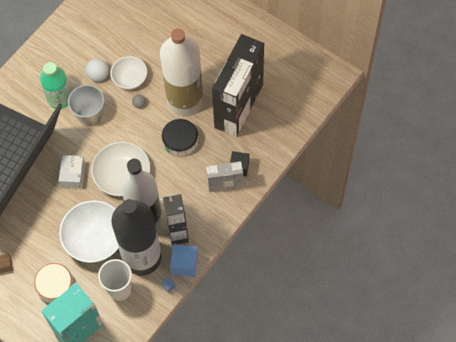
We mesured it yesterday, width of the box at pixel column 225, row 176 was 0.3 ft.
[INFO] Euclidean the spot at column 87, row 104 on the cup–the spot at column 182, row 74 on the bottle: 1.2 ft
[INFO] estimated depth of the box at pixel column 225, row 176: 9.2 ft
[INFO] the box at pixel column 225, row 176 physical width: 0.3 ft
